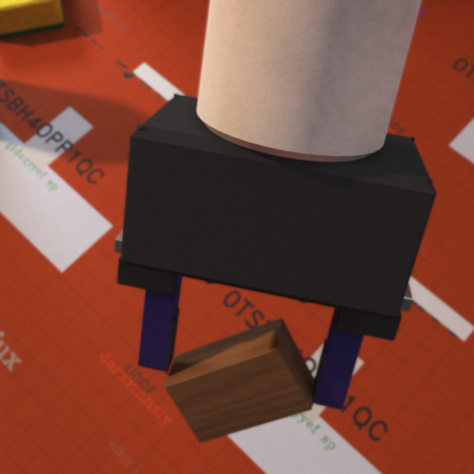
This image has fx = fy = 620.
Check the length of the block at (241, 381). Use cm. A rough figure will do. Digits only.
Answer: 6
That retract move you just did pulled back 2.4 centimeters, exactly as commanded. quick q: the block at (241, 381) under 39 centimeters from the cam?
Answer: Yes.
